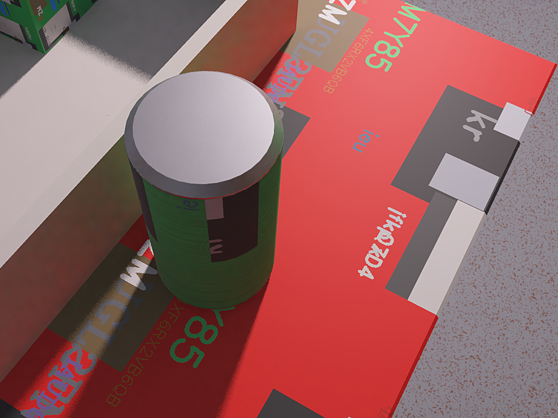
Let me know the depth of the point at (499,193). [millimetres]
Around 1249 mm

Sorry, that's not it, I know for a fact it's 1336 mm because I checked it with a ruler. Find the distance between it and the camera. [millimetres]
1336 mm

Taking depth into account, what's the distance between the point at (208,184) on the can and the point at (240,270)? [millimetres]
Around 83 mm

